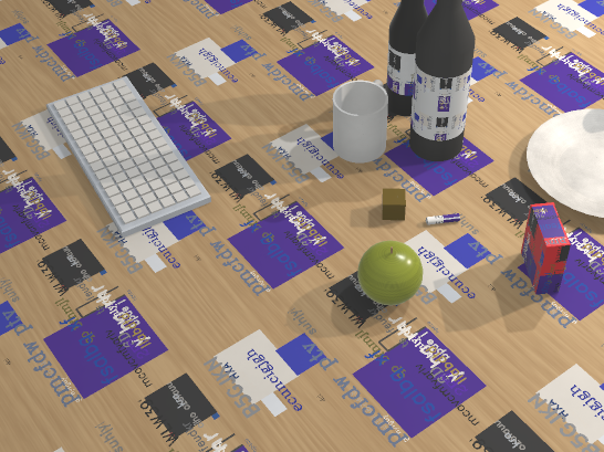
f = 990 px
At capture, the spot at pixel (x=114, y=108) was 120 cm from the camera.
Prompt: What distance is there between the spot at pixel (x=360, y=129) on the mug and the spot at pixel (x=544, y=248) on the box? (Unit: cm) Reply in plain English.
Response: 25.9 cm

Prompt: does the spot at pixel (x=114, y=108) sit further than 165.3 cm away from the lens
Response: nope

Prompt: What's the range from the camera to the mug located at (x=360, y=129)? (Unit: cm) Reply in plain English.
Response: Depth: 110.3 cm.

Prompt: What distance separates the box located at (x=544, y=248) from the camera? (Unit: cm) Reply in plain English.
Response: It's 95.5 cm away.

